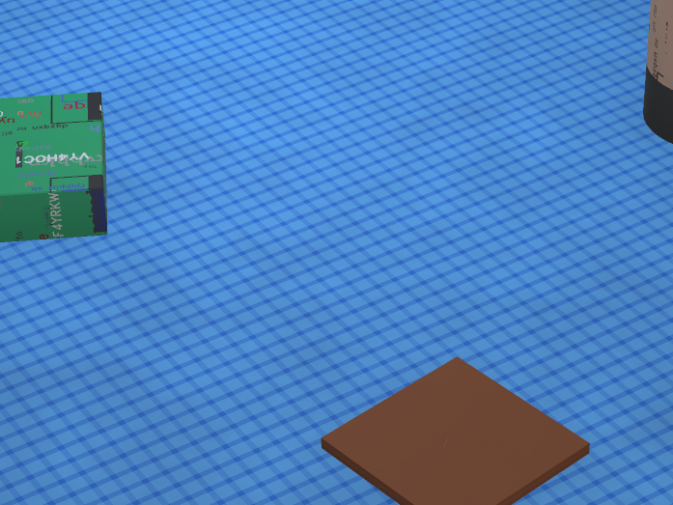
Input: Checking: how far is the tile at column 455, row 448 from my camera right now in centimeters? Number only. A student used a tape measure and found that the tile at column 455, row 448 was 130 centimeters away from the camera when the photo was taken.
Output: 130
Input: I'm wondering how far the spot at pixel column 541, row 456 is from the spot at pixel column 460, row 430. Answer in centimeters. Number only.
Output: 5
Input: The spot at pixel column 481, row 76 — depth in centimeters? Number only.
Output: 164
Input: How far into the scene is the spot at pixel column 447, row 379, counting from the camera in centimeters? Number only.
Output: 135
